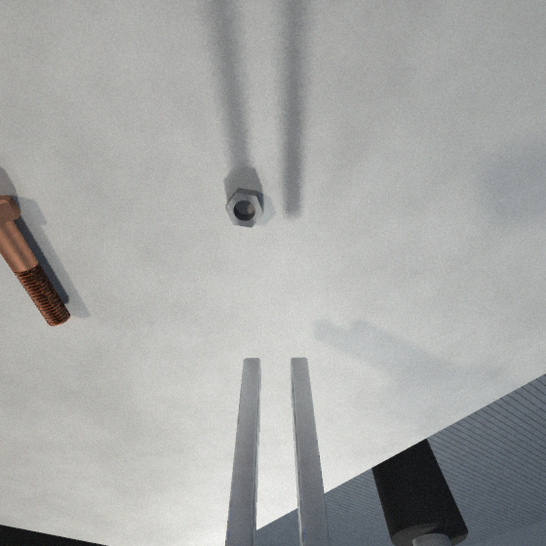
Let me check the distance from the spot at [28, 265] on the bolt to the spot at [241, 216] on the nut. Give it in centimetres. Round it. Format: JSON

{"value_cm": 11}

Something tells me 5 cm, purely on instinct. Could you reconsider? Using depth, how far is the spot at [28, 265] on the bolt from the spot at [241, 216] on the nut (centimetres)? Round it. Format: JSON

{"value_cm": 11}

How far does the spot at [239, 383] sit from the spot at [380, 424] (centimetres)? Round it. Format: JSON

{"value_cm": 13}

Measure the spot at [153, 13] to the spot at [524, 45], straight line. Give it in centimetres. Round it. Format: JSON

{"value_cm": 14}

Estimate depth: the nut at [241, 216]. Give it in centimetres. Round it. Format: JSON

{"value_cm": 15}

